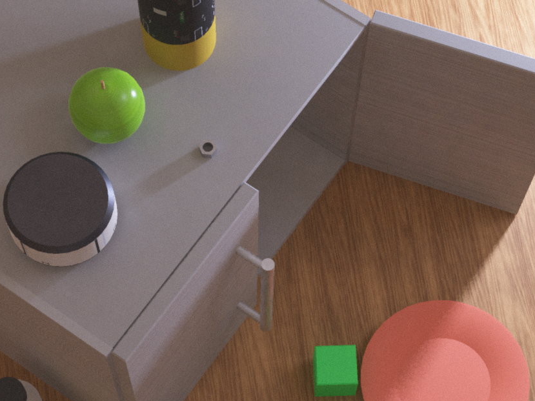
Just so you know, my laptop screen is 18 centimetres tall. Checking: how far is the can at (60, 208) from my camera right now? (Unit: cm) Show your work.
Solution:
Actual size ≈ 8.4 cm
Endpoints: (7, 224), (114, 193)
Size in pixels = √((114 − 7)² + (224 − 193)²) = 111 px
Focal length ≈ 1380 px
Depth = focal length × actual size / size in pixels = 1380 × 8.4 / 111 = 104.4 cm
